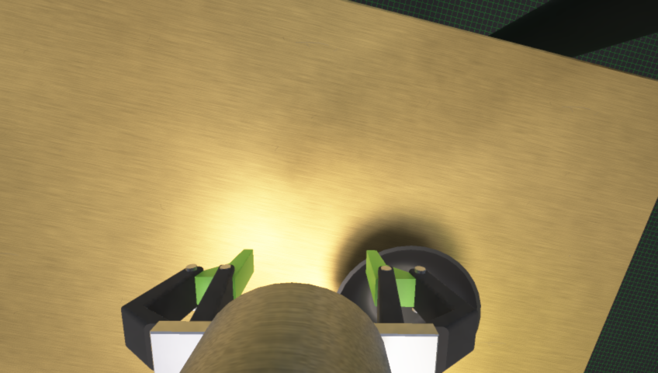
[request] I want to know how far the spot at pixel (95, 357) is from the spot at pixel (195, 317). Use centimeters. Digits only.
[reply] 24.6
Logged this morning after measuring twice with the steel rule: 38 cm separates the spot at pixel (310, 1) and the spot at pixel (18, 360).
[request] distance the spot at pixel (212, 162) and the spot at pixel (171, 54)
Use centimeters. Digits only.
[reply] 8.2
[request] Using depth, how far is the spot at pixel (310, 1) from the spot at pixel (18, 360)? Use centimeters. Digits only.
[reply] 38
